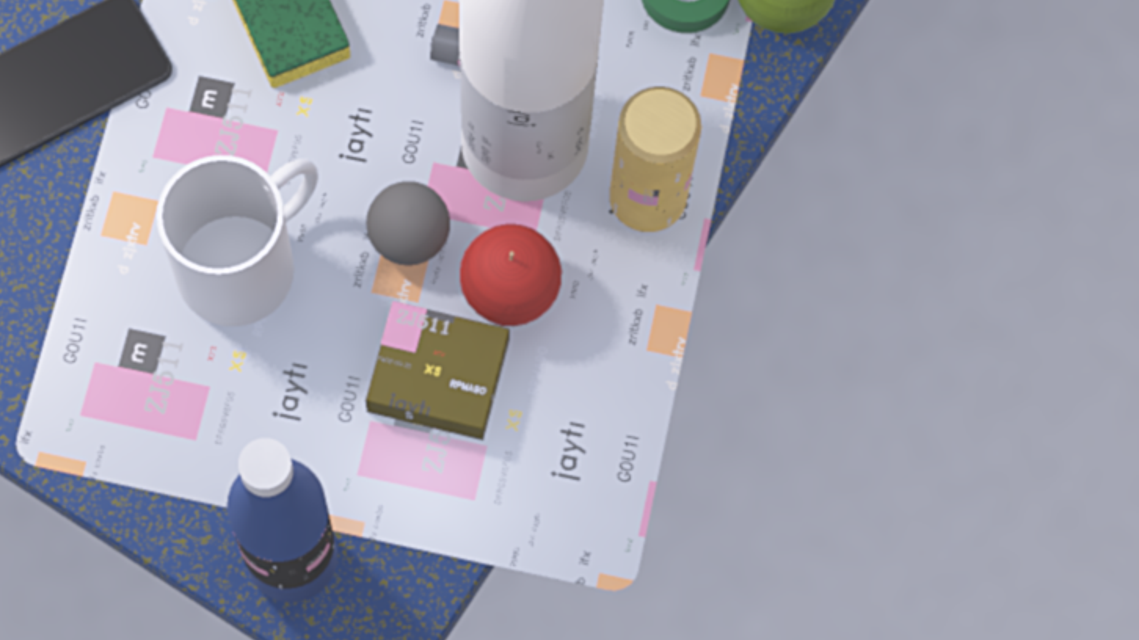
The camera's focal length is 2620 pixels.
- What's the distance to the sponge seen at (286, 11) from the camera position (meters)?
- 1.81m.
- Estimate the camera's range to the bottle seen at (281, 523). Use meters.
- 1.55m.
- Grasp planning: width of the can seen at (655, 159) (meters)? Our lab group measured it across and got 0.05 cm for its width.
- 0.05 cm can't be right. It looks like about 0.05m.
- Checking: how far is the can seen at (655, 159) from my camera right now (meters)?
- 1.66m.
